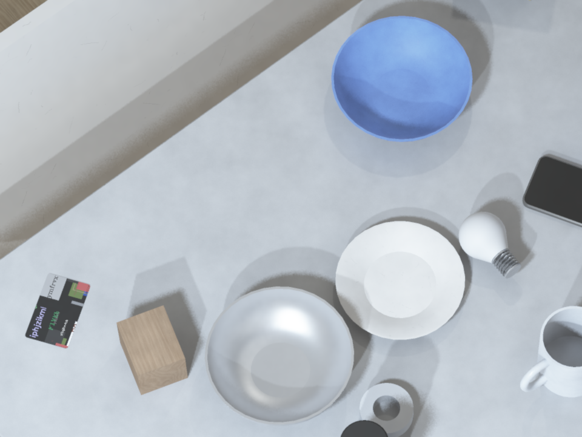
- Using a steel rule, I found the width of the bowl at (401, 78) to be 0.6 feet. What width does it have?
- 0.6 feet.
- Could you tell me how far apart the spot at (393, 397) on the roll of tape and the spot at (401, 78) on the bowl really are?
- 1.5 feet.
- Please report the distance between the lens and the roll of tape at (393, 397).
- 13.2 feet.
